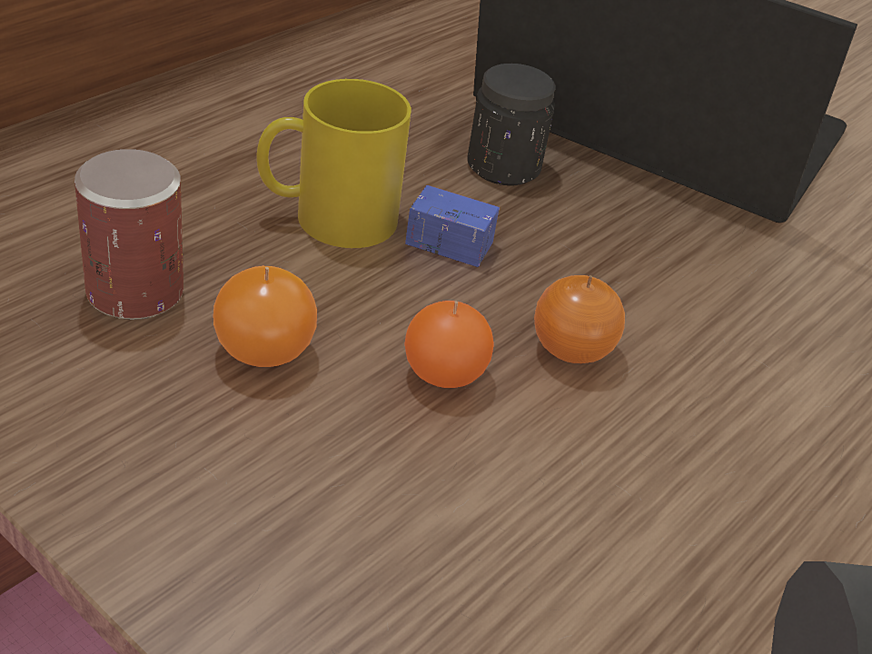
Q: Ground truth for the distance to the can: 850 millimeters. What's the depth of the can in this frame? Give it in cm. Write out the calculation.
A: Distance from the camera ≈ 85.0 cm (as stated)
No estimate is needed, so the answer is 85.0 cm.
